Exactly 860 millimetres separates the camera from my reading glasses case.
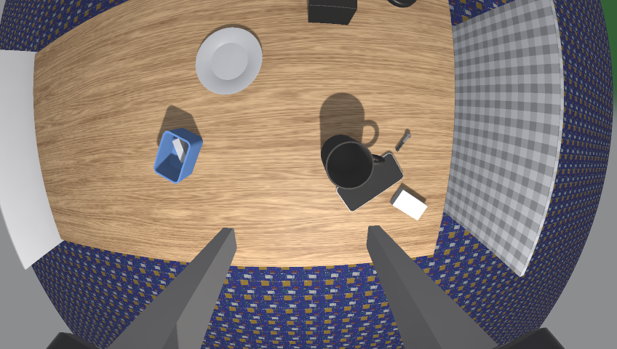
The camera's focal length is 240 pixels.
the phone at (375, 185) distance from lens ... 548 millimetres
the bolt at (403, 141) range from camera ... 519 millimetres
